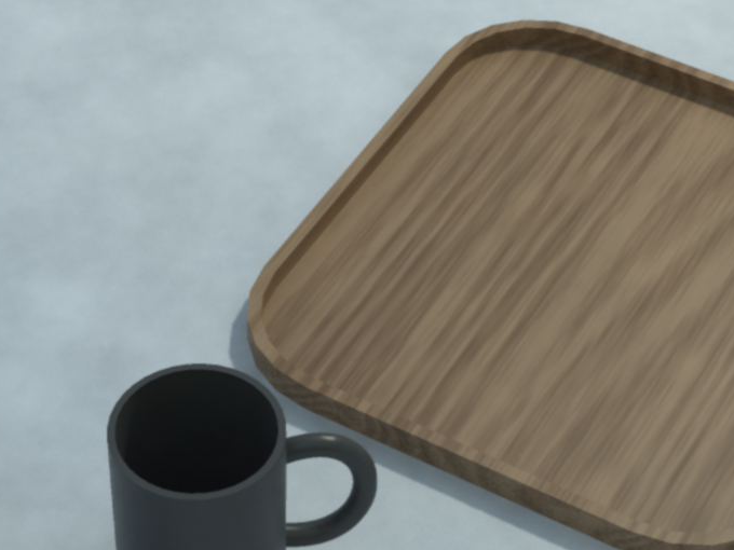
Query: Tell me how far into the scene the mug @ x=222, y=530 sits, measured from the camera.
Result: About 865 millimeters.
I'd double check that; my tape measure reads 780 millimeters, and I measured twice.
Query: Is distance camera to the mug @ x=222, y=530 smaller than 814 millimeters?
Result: Yes.
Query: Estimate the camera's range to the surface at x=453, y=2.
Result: About 1088 millimeters.
